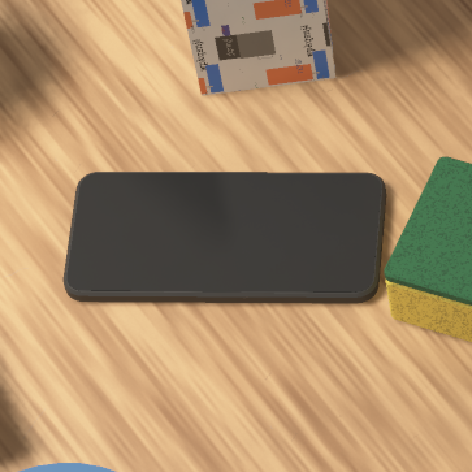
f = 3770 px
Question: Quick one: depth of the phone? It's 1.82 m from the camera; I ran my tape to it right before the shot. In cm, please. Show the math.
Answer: Distance from the camera: about 182.0 cm (from the question)
So the depth is 182.0 cm.
